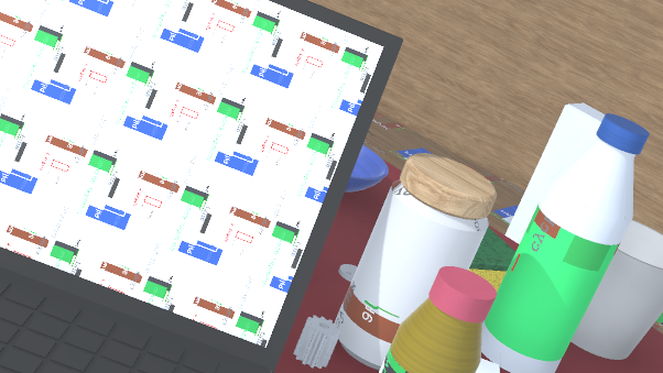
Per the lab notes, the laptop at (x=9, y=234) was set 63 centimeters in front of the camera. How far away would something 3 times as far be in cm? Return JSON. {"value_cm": 189}
